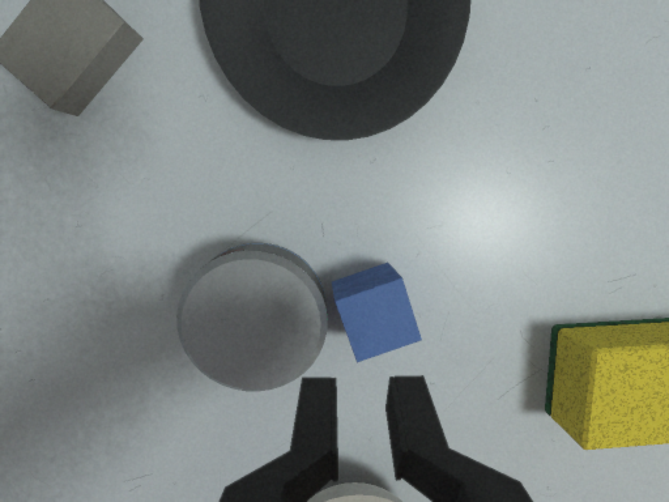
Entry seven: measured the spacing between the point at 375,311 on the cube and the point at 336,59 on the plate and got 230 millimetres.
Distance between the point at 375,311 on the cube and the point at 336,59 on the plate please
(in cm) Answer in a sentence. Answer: Measured in 3D, the distance from the point at 375,311 on the cube to the point at 336,59 on the plate is 23 cm.
